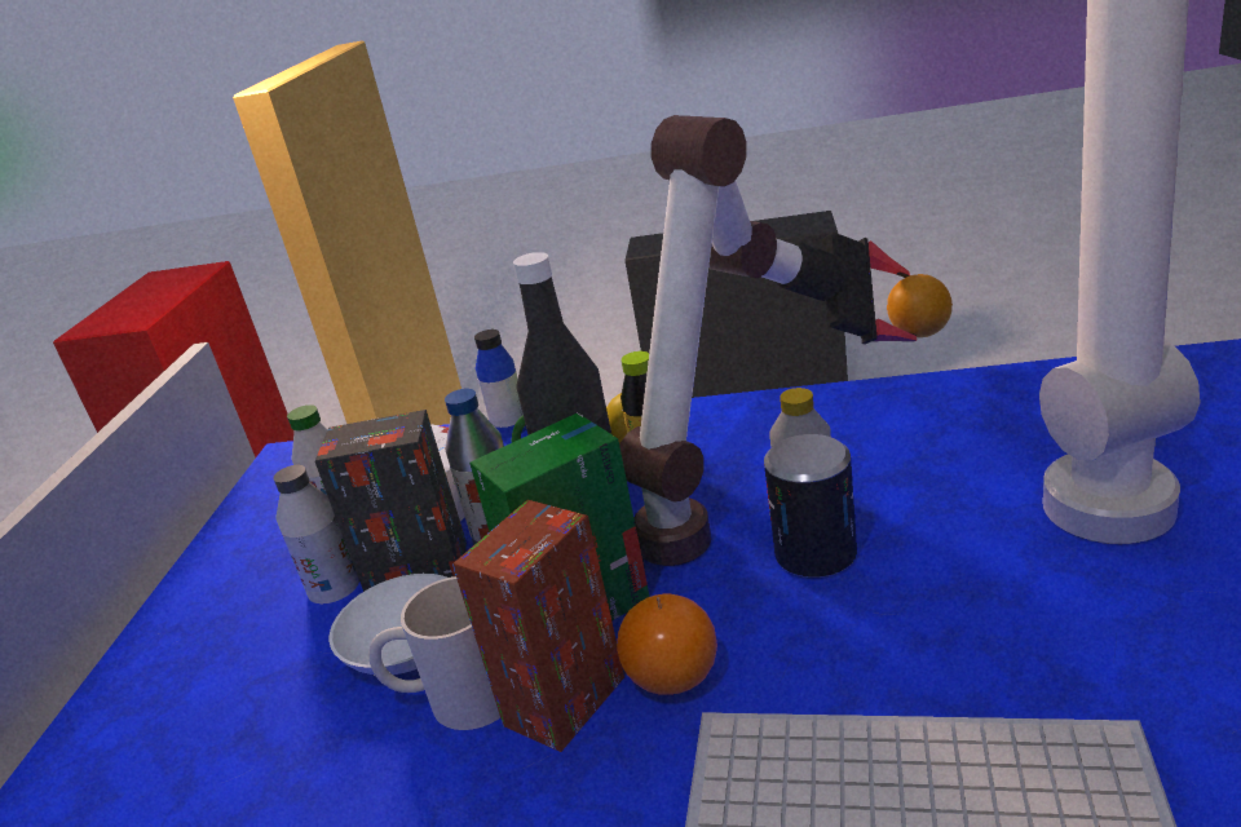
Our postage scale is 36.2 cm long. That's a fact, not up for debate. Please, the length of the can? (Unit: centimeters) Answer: About 12.6 cm
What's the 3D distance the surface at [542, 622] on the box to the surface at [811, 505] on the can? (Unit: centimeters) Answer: About 26.2 cm
